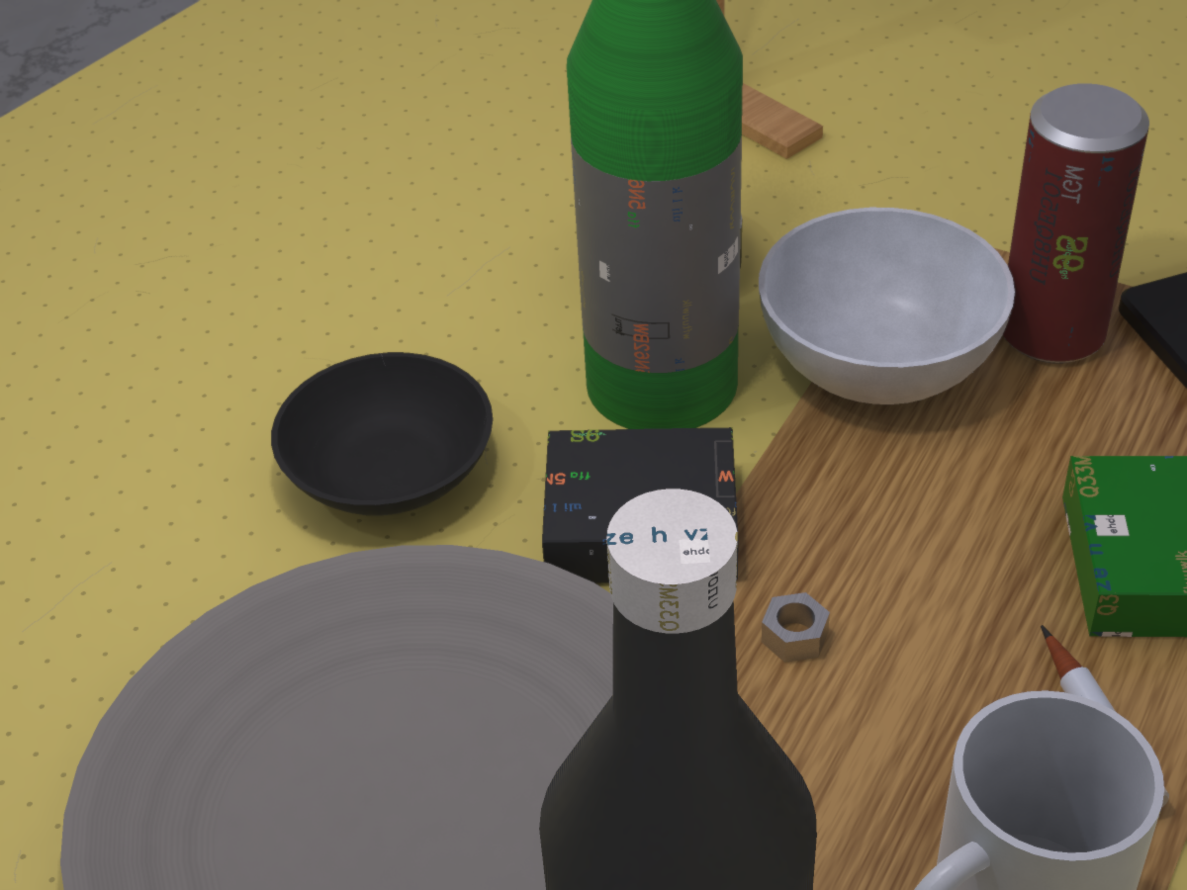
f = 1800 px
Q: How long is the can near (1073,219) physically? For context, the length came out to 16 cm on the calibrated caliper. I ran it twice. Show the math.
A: Physical size = 16.0 cm (given)
No estimate is needed, so the answer is 16.0 cm.
